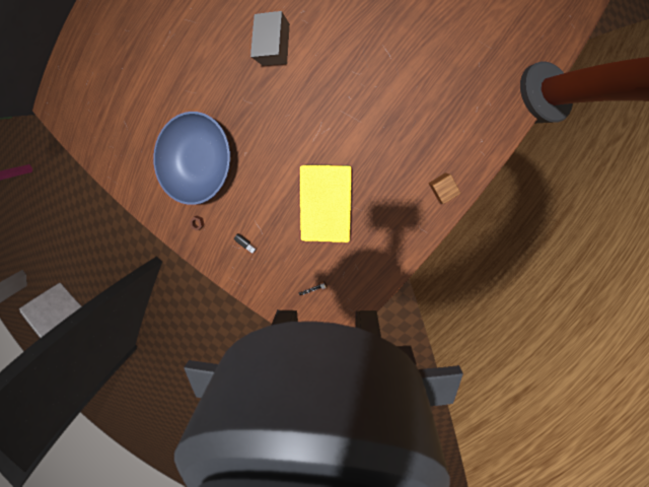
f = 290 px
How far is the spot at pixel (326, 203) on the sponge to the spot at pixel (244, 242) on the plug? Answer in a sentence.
It comes to 135 mm.
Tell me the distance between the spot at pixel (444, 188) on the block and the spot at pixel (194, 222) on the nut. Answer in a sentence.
I get 360 mm.
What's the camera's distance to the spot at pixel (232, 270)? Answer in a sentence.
That's 436 mm.
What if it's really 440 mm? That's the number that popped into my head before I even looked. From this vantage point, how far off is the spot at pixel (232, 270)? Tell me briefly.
Somewhere near 436 mm.
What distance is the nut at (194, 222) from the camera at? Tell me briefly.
Roughly 414 mm.
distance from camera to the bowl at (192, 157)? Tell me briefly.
Roughly 381 mm from the viewpoint.
